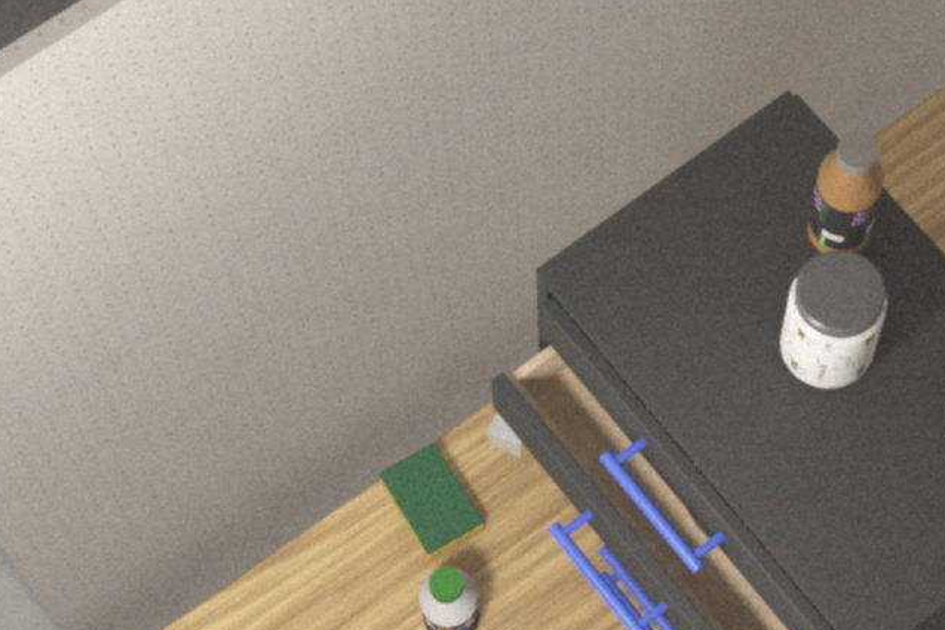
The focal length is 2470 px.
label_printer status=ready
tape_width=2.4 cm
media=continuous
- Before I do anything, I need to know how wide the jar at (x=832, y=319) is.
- approx. 7 cm
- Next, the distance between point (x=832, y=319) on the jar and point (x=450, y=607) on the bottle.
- approx. 54 cm
